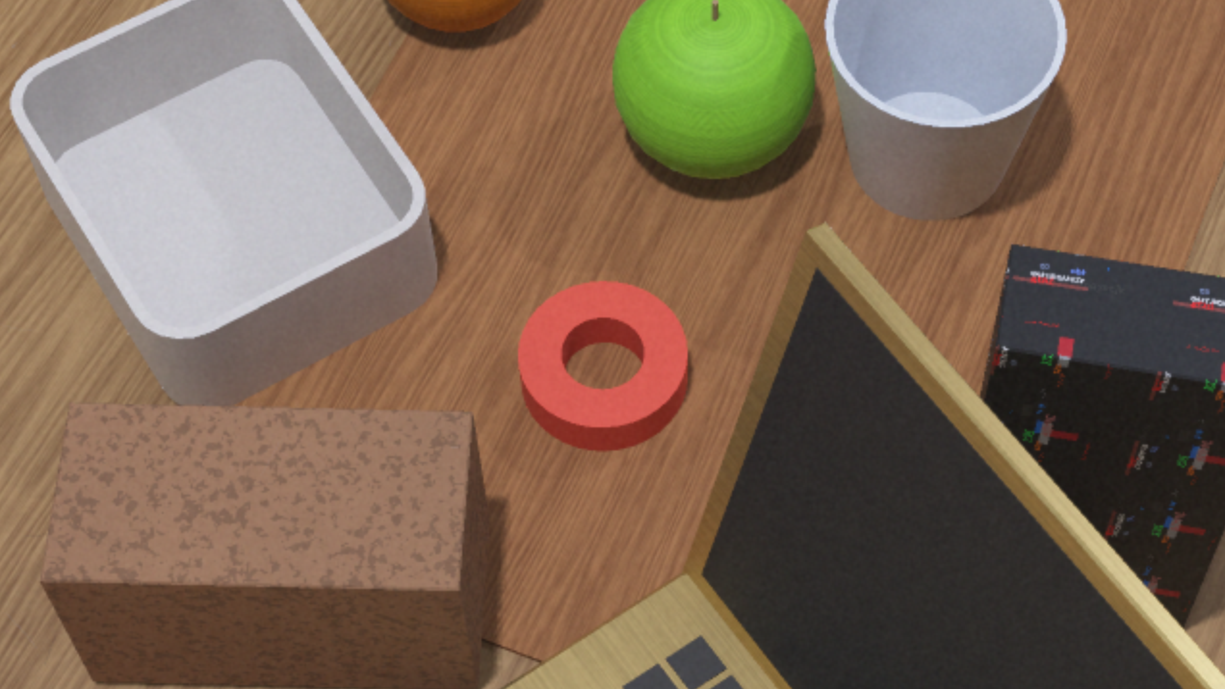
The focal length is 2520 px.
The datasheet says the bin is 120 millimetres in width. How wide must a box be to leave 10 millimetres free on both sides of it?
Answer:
140 millimetres
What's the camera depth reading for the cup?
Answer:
993 millimetres
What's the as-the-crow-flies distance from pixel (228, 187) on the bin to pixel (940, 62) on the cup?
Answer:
284 millimetres
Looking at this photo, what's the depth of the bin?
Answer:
983 millimetres
